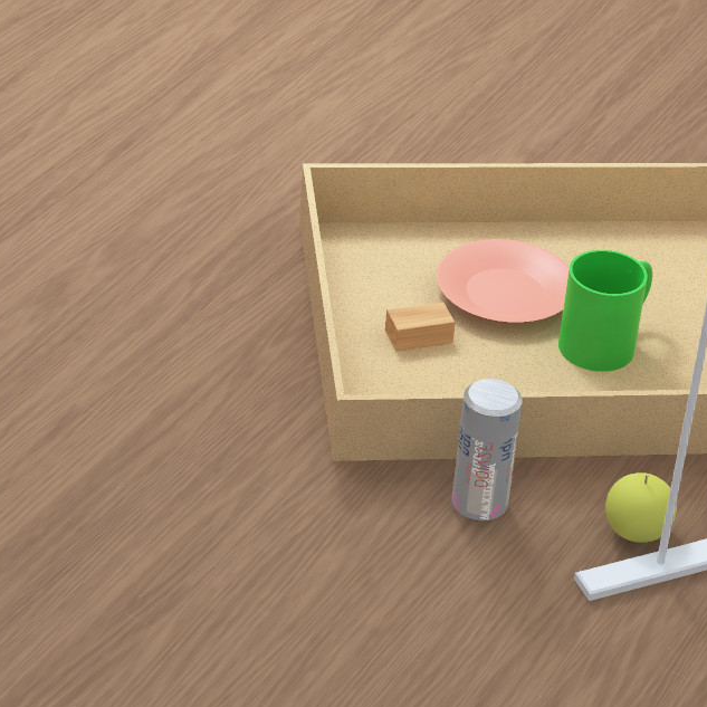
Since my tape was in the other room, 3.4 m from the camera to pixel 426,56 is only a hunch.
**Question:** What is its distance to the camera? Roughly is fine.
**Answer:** 2.8 m

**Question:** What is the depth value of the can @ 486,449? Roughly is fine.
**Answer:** 2.1 m

